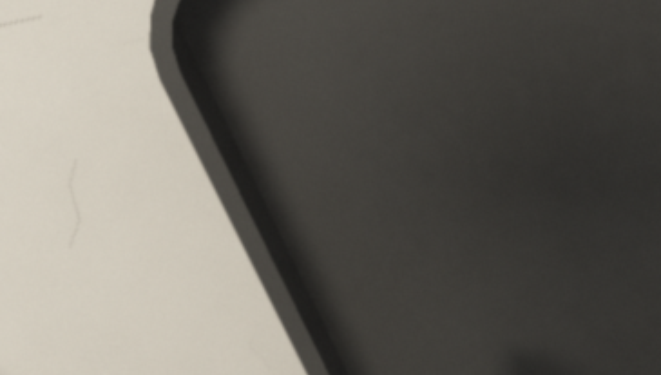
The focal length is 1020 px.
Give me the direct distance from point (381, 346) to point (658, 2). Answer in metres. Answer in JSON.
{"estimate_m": 0.067}
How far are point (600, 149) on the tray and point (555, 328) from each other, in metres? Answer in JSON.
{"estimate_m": 0.031}
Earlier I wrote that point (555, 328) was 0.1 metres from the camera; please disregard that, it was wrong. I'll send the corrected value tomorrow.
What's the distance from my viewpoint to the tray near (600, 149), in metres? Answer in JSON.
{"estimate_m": 0.161}
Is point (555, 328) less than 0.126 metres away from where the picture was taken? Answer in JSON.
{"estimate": false}
